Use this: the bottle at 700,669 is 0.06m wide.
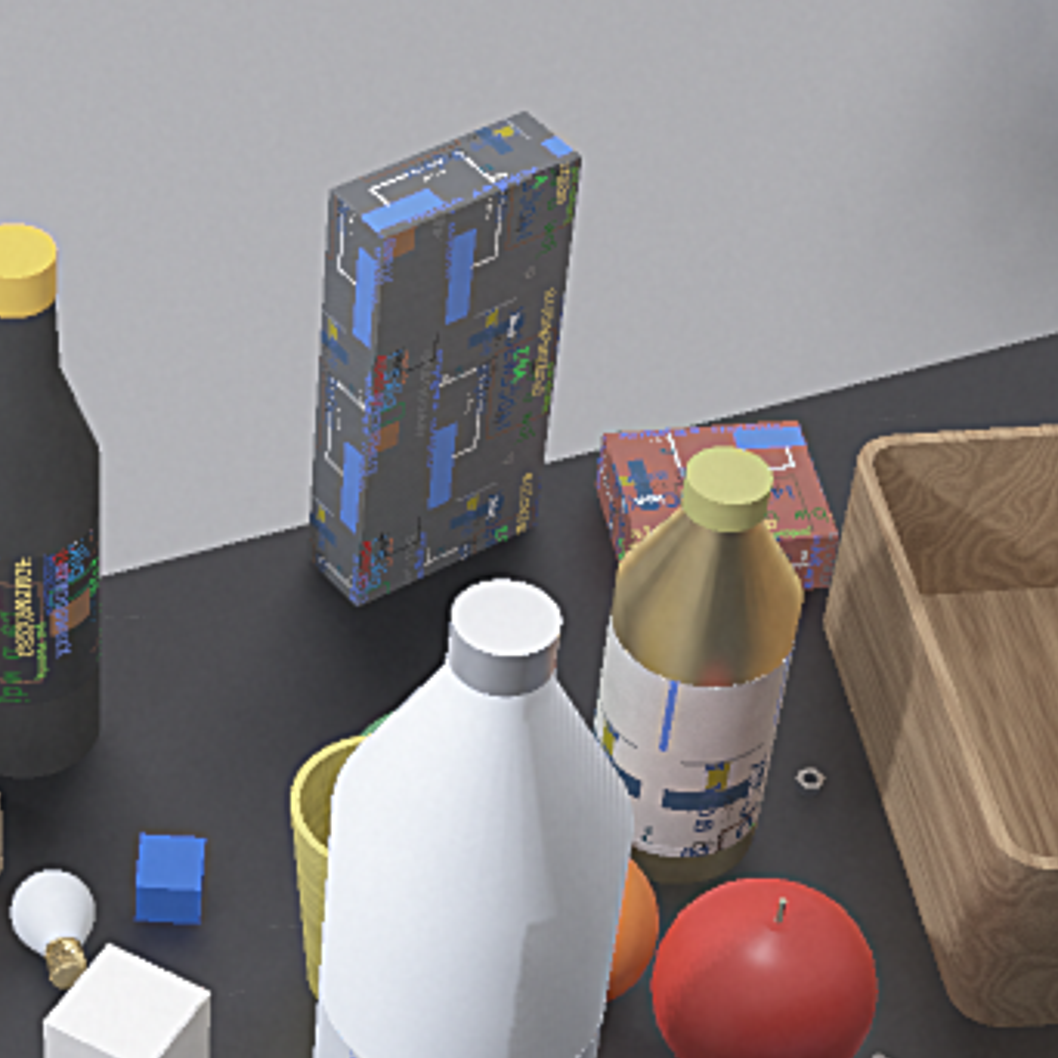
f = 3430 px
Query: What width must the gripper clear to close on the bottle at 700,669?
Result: 0.06m
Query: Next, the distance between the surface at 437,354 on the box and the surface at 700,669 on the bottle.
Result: 0.17m
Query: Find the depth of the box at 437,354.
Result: 1.24m
